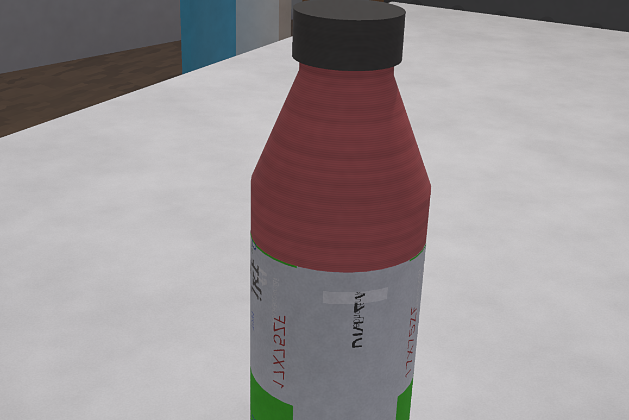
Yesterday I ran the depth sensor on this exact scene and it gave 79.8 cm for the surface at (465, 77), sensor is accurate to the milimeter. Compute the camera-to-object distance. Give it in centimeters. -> 79.8 cm.
